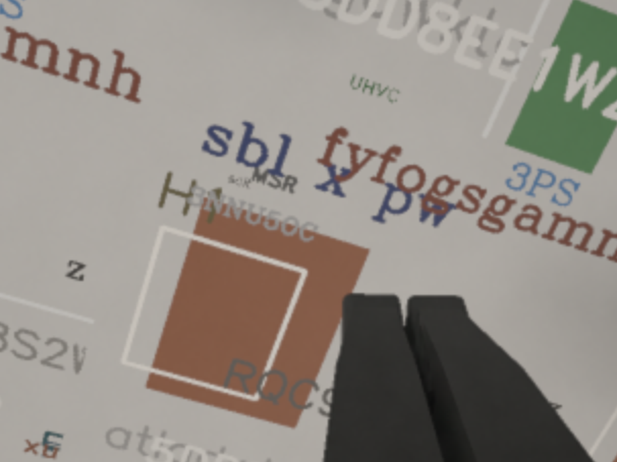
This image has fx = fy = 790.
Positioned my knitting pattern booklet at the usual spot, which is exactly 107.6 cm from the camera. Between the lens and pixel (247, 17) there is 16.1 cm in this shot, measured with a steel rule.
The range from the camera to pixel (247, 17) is 16.1 cm.
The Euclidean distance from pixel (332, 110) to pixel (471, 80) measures 3 cm.
